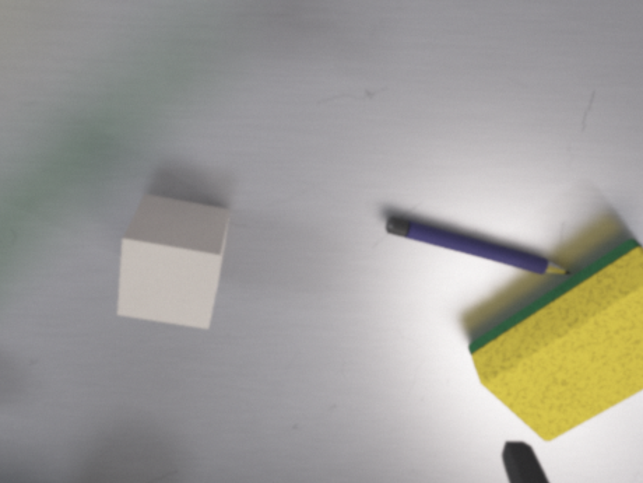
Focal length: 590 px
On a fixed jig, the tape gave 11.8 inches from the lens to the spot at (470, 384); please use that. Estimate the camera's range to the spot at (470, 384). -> 11.8 inches
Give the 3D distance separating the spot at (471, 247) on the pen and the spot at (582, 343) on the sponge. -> approx. 2.5 inches
